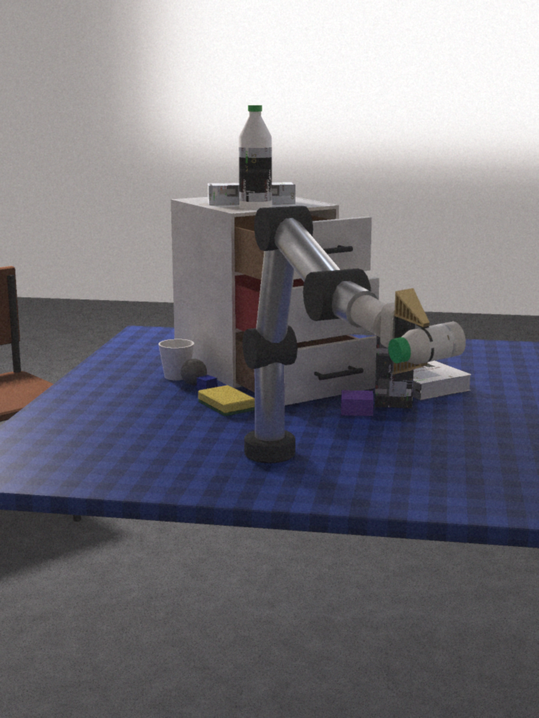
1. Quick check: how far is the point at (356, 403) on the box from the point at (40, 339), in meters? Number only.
4.34
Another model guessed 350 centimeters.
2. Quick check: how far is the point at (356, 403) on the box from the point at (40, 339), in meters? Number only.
4.34
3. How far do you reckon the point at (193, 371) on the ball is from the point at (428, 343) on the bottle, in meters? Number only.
1
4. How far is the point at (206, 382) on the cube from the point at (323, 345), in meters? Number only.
0.26
